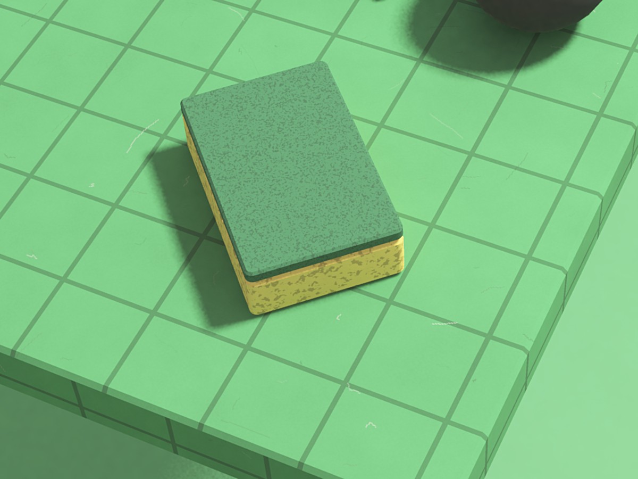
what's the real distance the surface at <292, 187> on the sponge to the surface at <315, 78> 5.8 centimeters
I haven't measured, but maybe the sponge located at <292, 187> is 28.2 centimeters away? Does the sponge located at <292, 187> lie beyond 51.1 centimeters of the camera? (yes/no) yes
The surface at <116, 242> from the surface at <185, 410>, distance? 8.6 centimeters
